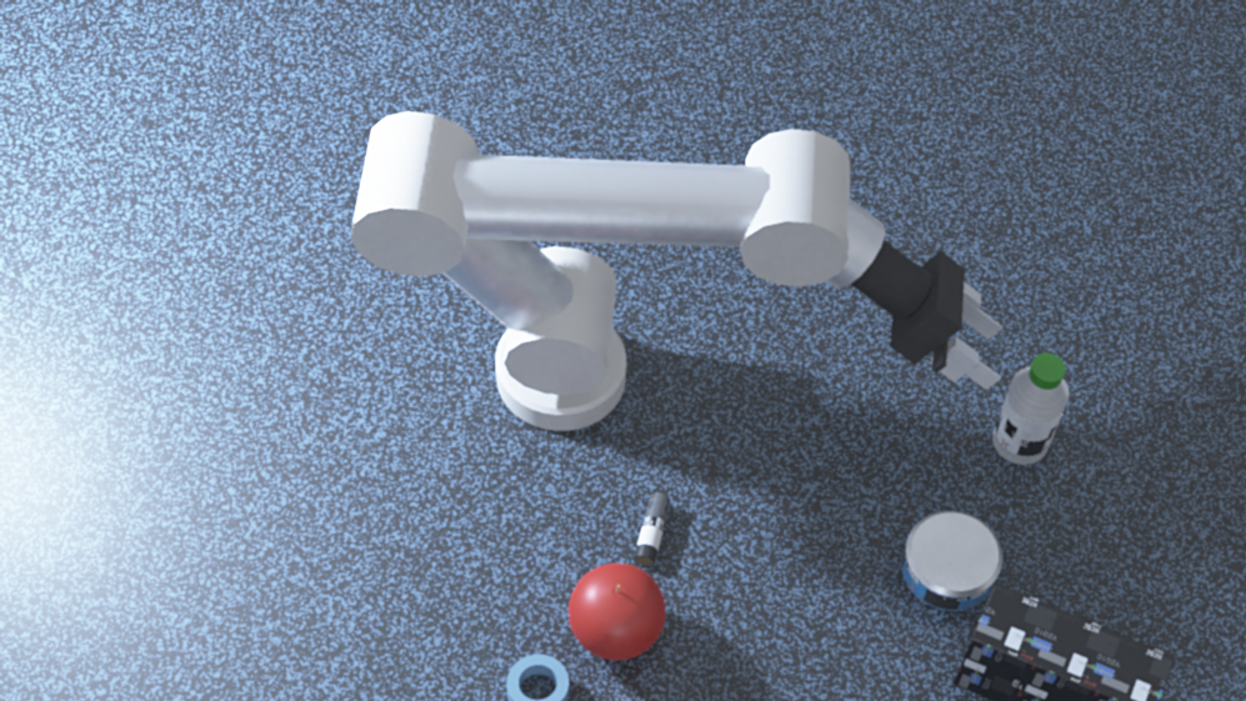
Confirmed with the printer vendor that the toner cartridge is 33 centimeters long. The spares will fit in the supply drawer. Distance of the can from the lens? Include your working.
True size: about 8.3 cm
Endpoints: (906, 546), (998, 576)
Apparent size = sqrt((998 - 906)^2 + (576 - 546)^2) = 97 px
Focal length: about 1930 px
Depth = focal length * true size / apparent size = 1930 * 8.3 / 97 = 165.1 cm
